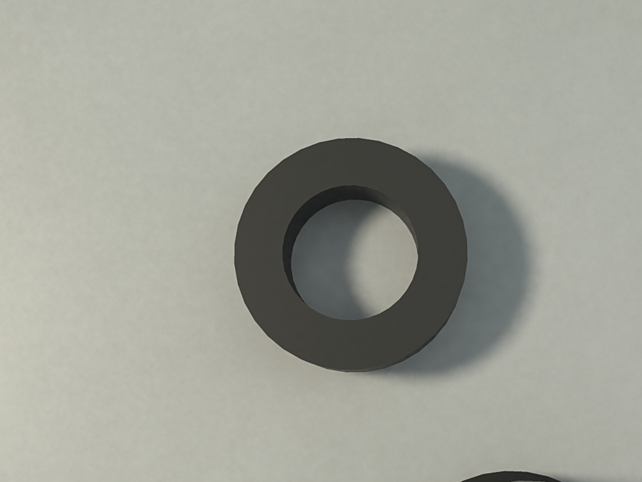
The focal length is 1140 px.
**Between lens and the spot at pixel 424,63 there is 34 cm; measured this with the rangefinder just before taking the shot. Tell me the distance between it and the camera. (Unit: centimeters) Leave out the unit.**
34

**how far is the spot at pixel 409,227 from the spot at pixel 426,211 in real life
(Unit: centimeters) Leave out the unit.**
2

